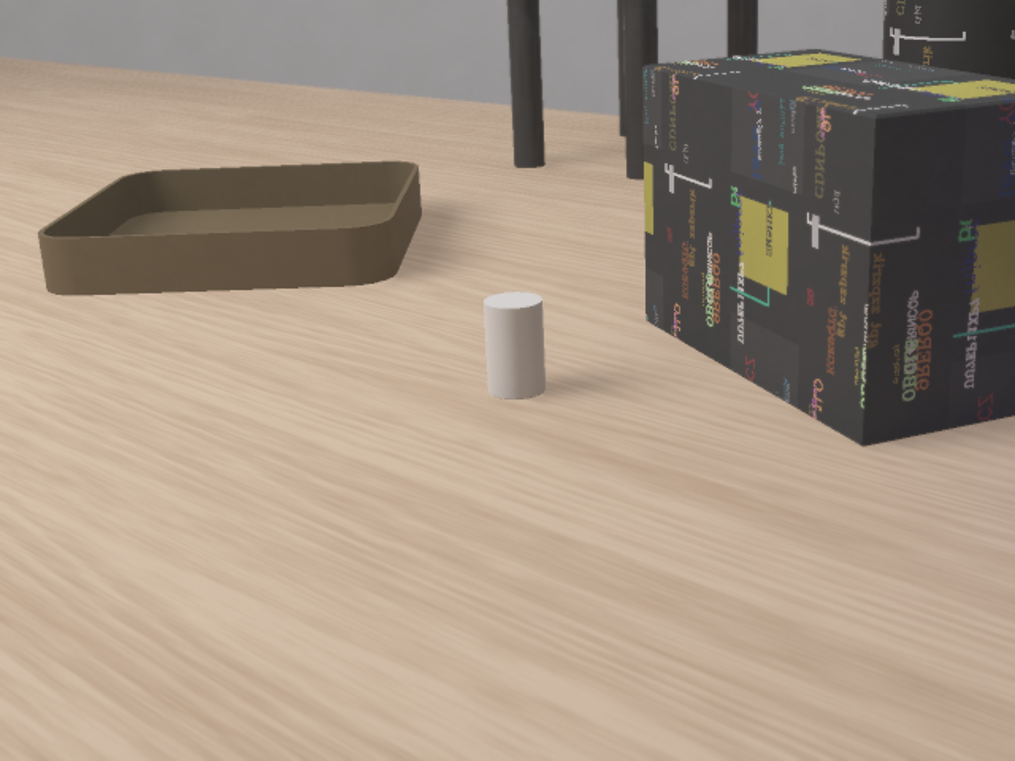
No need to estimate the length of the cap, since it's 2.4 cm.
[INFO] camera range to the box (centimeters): 27.7
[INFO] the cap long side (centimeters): 2.4
